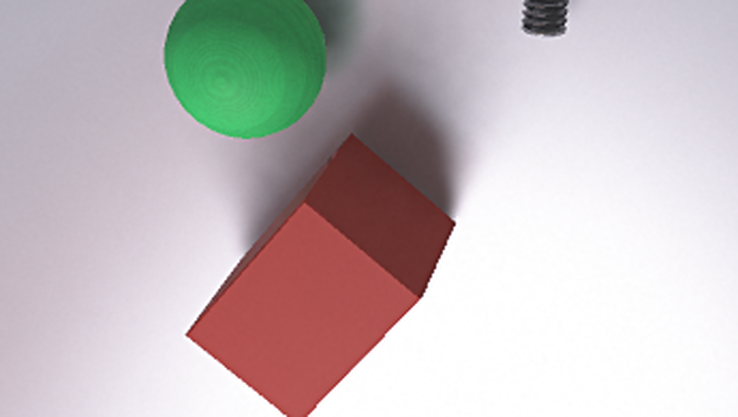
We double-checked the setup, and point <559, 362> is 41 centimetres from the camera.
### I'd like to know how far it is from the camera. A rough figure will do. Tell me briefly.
The camera is separated from point <559, 362> by 41 centimetres.

